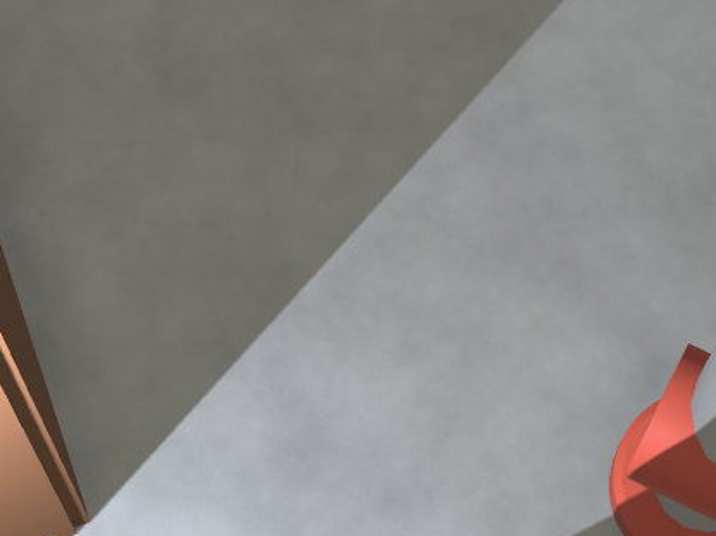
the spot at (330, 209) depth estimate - 1.7 meters.
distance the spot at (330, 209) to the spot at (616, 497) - 0.21 meters.
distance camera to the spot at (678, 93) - 1.72 meters.
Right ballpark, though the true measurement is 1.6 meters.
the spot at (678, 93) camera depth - 1.6 meters.
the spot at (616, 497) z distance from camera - 1.53 meters.
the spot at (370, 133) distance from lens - 1.59 meters.
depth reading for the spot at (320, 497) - 1.55 meters.
